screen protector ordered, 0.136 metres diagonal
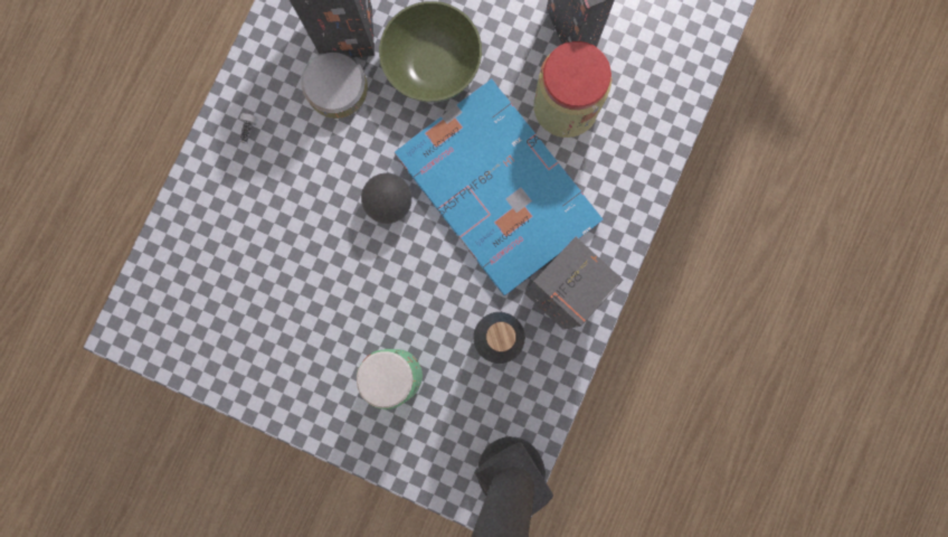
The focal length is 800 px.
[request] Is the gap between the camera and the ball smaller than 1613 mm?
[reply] Yes
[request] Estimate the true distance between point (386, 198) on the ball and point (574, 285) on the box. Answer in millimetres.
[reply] 283
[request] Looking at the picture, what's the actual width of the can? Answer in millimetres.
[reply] 90
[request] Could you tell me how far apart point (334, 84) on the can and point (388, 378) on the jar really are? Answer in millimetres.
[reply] 403
